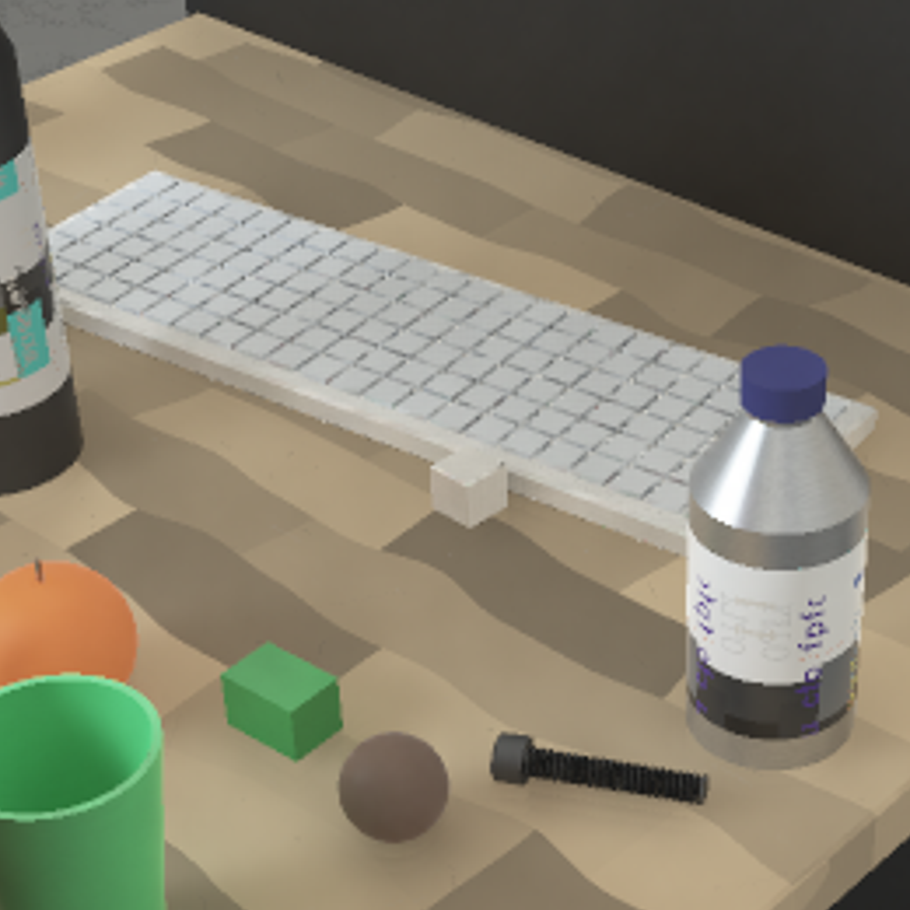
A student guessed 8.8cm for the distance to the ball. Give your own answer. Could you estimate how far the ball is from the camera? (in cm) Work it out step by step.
Real span ≈ 3.7 cm
Opposite edges: (341, 787), (446, 787)
Span in pixels = 446 − 341 = 105 px
Focal length ≈ 2360 px
Distance = focal length × real span ÷ span in pixels = 2360 × 3.7 ÷ 105 = 83.2 cm
